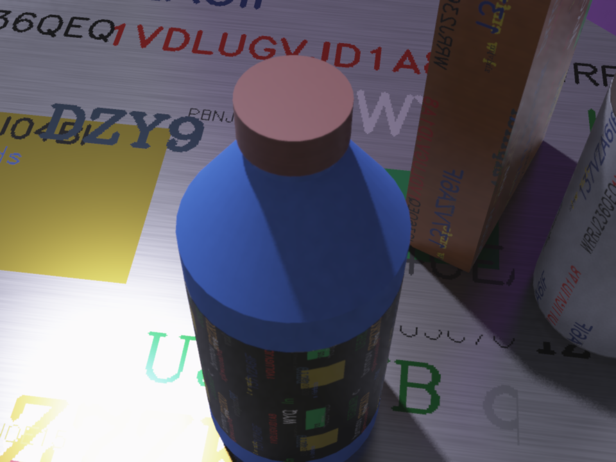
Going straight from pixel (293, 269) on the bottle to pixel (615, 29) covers 13 inches.
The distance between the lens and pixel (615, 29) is 19 inches.
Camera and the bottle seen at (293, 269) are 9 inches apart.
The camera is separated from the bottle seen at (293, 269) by 9 inches.
